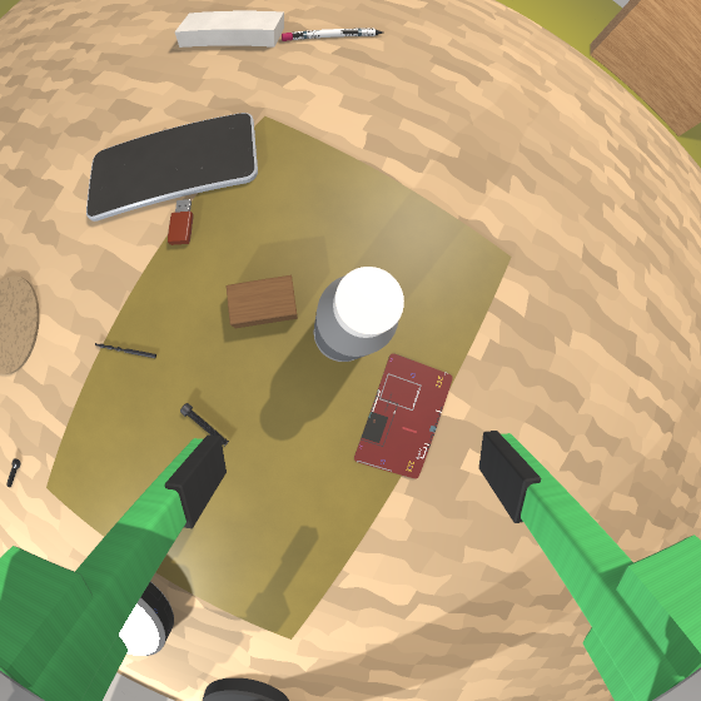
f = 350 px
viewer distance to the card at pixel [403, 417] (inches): 10.3
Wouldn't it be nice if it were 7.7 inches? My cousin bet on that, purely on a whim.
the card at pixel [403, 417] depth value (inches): 10.3
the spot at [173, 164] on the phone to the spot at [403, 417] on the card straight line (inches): 11.1
